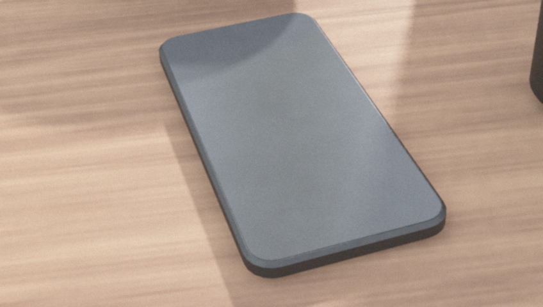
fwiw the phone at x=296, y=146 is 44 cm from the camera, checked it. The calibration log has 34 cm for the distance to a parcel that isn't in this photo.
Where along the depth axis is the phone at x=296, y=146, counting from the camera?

According to the information above, 44 cm.

